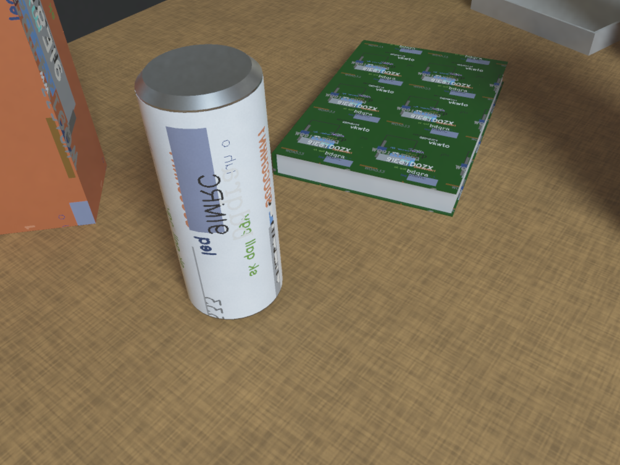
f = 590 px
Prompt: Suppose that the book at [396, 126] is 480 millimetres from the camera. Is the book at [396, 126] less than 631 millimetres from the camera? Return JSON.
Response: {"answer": true}

